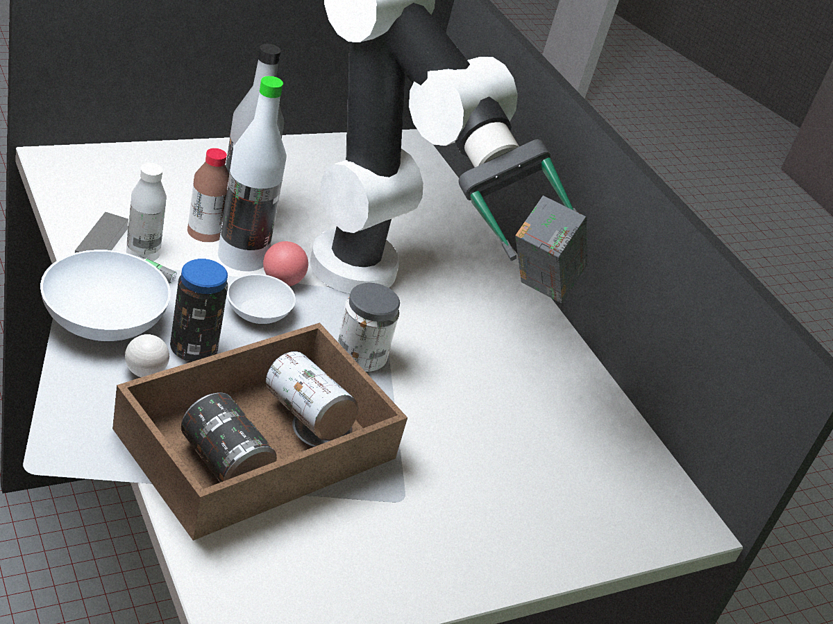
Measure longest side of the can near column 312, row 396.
0.13 m
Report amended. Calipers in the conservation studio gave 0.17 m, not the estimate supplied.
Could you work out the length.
0.17 m
